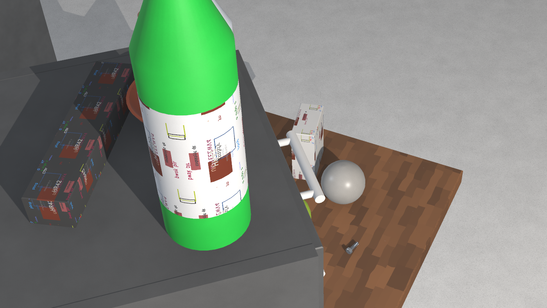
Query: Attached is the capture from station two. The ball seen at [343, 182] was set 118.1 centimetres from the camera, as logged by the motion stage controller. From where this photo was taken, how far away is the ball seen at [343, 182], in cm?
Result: 118.1 centimetres, as you mentioned.
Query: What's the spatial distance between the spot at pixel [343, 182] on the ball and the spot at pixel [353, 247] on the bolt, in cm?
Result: It comes to 9.6 centimetres.
